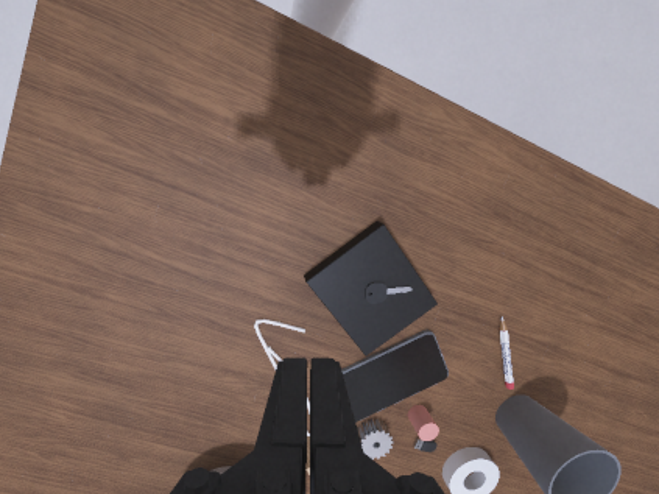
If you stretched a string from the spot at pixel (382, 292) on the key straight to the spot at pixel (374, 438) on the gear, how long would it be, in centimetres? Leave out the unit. 19.5
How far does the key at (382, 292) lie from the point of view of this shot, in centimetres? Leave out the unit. 35.2
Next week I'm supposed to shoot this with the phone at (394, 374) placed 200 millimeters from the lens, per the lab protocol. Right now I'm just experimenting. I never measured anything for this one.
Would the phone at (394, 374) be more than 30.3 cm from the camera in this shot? Yes
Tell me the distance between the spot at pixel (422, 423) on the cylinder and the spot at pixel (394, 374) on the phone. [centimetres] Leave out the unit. 6.7
